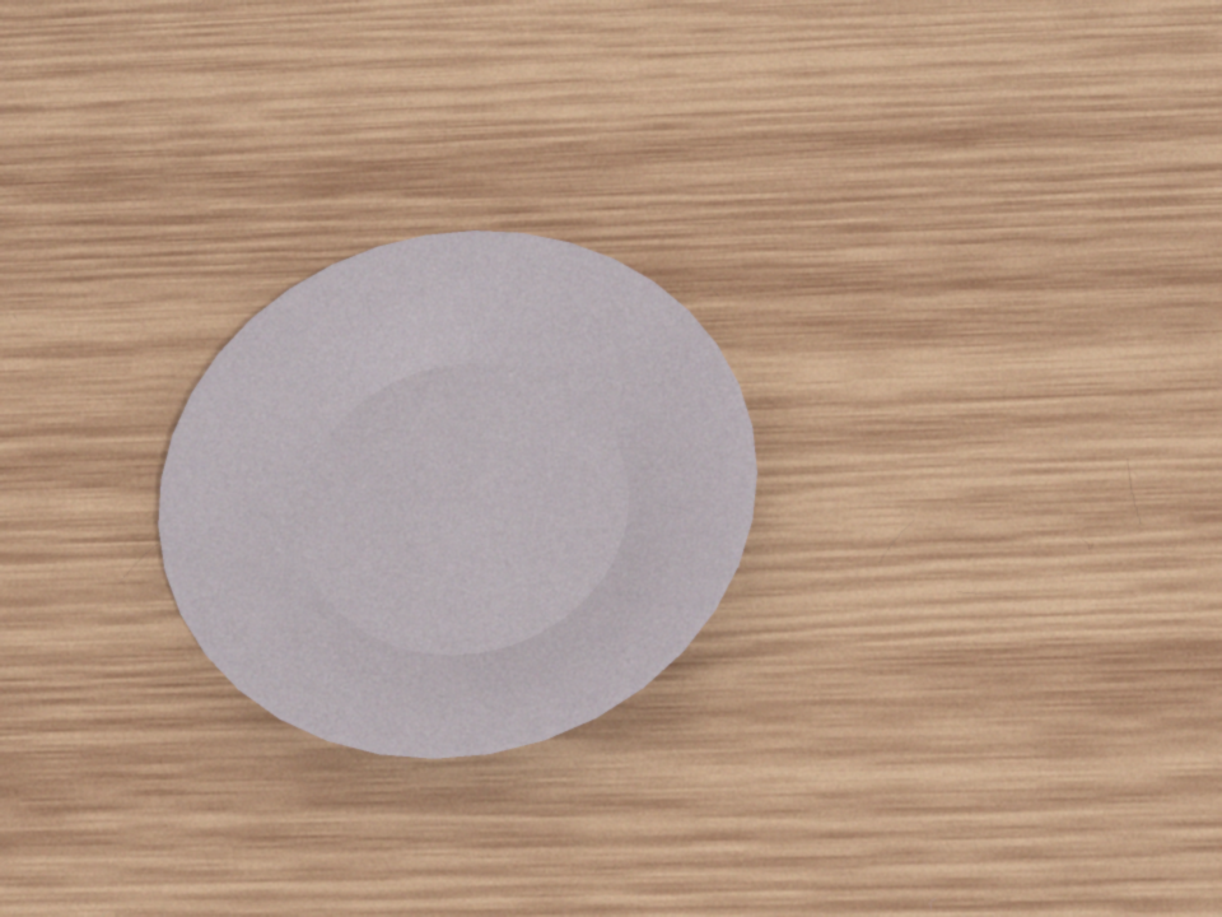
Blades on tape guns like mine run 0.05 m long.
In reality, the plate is 0.17 m wide.
